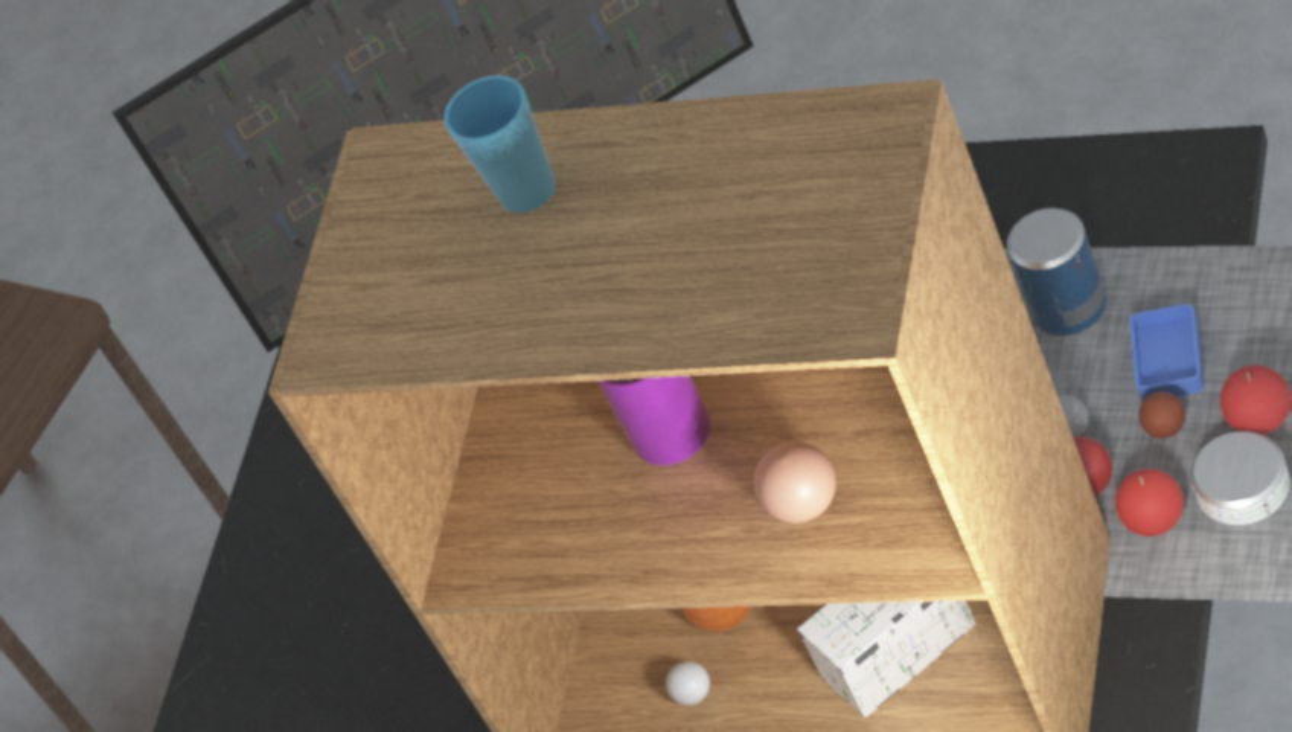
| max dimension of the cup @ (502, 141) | 0.11 meters |
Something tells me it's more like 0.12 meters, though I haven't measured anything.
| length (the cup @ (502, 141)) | 0.11 meters |
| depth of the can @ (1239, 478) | 2.97 meters |
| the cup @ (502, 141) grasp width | 0.06 meters |
